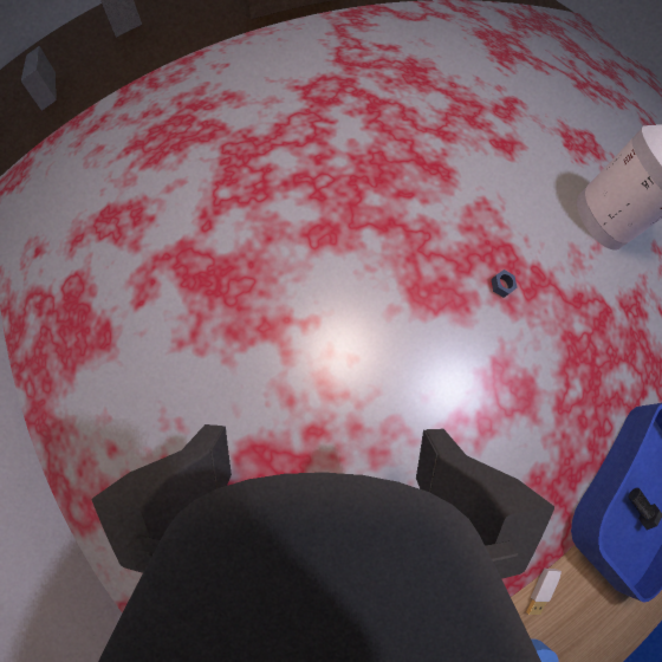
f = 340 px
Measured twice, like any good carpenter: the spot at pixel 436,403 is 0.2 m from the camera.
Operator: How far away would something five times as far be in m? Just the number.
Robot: 1
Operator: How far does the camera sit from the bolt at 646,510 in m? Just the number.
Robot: 0.162
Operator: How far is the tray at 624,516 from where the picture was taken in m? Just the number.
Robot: 0.174
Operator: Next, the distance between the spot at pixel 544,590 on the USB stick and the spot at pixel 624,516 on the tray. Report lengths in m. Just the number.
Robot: 0.093
